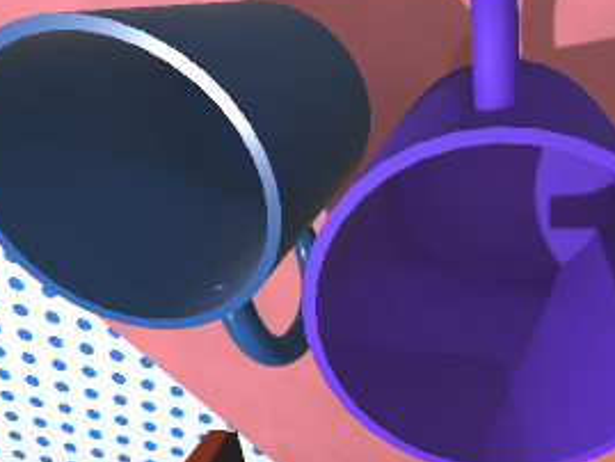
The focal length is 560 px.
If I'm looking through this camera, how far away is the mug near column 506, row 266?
About 22.2 cm.
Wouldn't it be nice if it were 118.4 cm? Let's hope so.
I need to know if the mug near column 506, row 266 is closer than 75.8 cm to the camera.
Yes.
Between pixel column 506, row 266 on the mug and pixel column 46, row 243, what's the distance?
About 15.4 cm.
